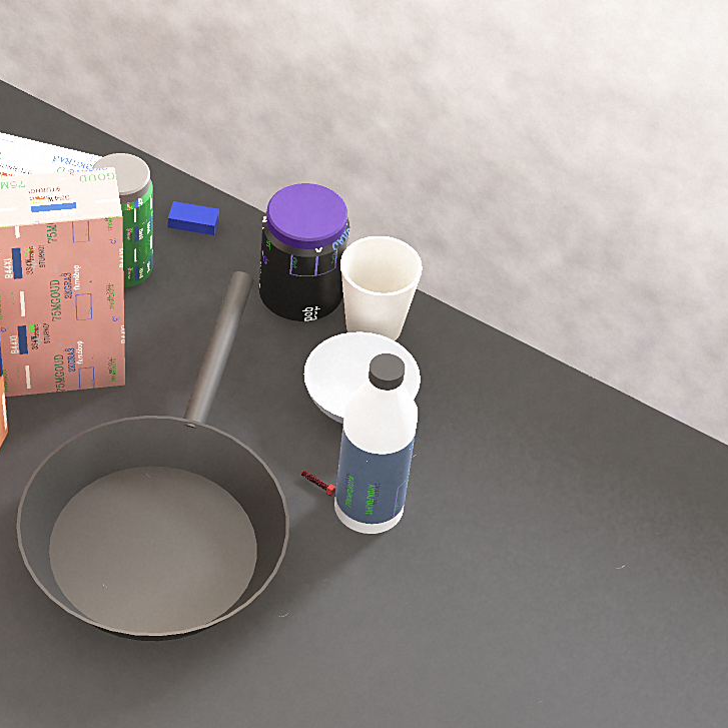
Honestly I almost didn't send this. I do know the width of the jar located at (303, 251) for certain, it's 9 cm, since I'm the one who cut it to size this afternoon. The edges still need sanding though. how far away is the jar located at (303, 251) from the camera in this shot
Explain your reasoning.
Physical size ≈ 9.0 cm, as given
Edge pixels: (262, 249), (342, 254)
Size in pixels = √((342 - 262)² + (254 - 249)²) = 80 px
Focal length ≈ 2120 px
Depth = focal length × physical size / size in pixels = 2120 × 9.0 / 80 = 238.5 cm
